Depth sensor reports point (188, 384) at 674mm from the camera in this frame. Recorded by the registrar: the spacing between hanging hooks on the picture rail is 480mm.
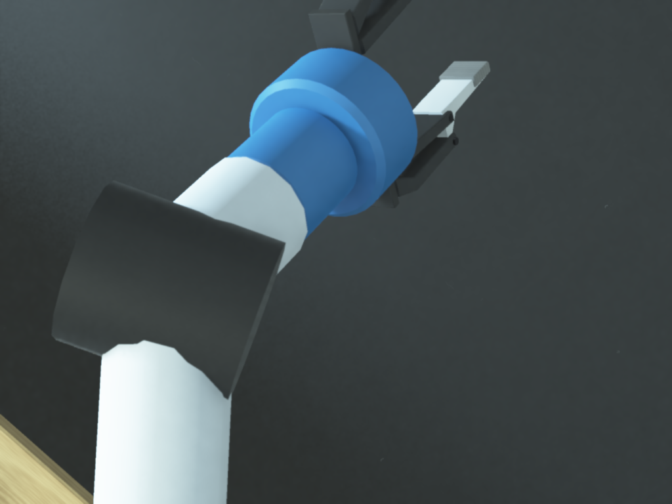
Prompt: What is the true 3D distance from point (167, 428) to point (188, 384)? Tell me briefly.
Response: Straight line: 23mm.

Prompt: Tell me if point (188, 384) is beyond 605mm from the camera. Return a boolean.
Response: true

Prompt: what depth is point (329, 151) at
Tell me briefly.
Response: 770mm from the camera.

